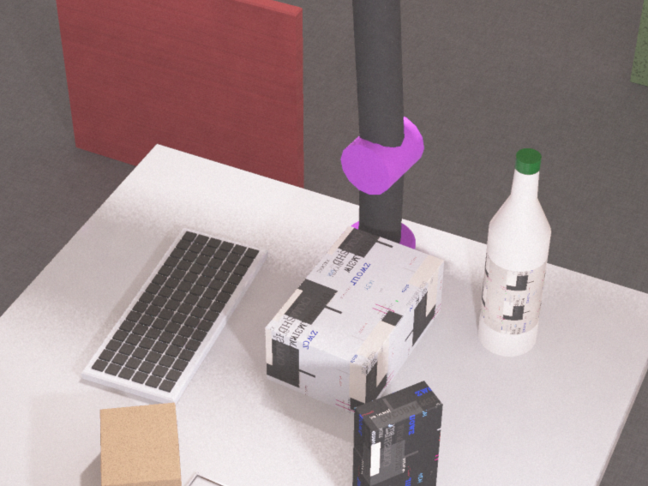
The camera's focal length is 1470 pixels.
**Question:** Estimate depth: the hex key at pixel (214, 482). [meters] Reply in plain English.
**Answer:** The range from the camera to the hex key at pixel (214, 482) is 1.75 meters.

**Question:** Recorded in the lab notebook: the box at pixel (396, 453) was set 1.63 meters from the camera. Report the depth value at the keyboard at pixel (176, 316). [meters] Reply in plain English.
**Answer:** The depth of the keyboard at pixel (176, 316) is 1.93 meters.

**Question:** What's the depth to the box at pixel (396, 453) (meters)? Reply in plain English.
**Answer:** Relative to the camera, the box at pixel (396, 453) sits at a depth of 1.63 meters.

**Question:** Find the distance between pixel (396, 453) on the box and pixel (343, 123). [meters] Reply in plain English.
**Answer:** The segment joining pixel (396, 453) on the box and pixel (343, 123) has a length of 2.18 meters.

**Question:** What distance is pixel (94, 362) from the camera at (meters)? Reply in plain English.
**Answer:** The range from the camera to pixel (94, 362) is 1.87 meters.

